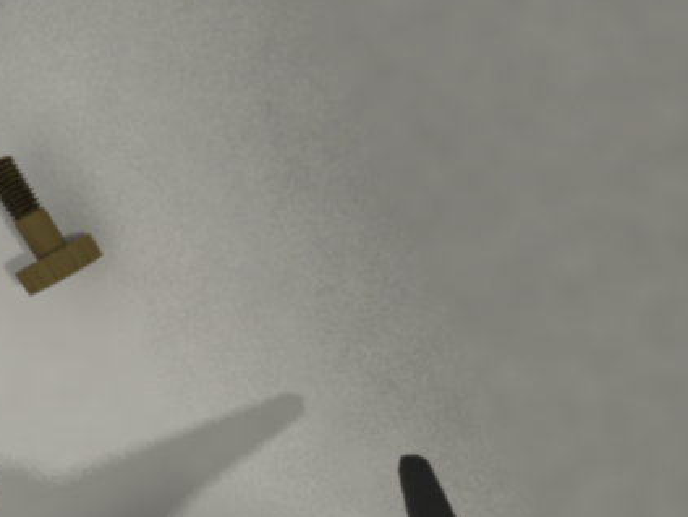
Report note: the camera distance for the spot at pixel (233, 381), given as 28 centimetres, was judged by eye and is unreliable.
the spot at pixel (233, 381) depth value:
14 centimetres
